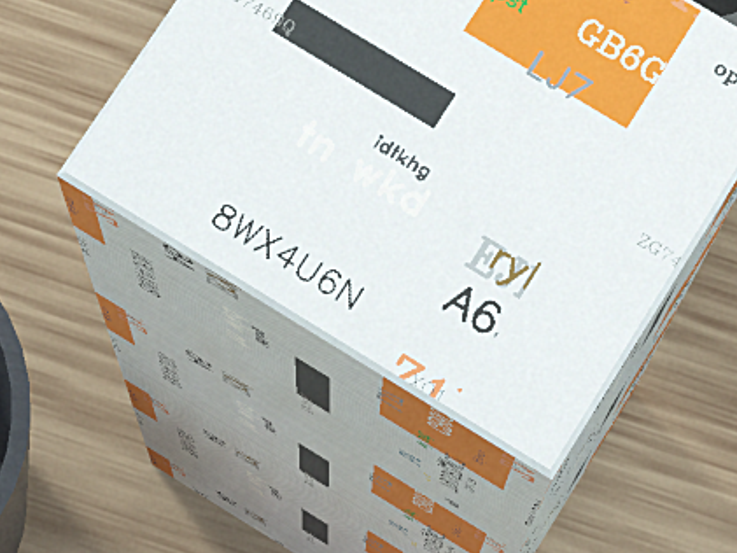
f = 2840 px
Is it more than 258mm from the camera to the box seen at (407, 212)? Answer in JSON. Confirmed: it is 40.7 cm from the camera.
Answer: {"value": true}
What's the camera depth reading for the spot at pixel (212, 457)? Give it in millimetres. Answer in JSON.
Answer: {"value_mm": 573}
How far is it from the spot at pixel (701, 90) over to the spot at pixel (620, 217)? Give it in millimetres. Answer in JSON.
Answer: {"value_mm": 23}
